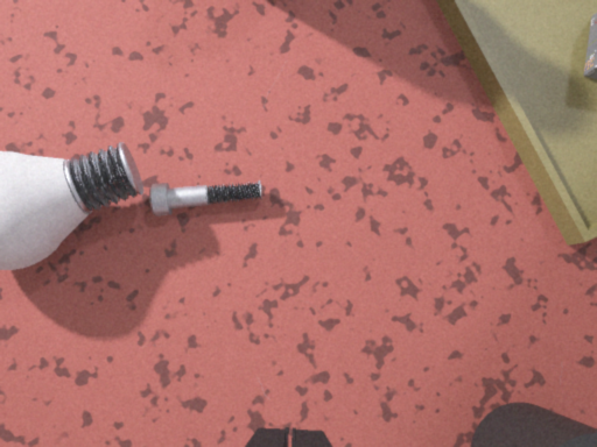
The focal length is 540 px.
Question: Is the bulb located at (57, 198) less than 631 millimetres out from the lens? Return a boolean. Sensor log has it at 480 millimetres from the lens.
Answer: True

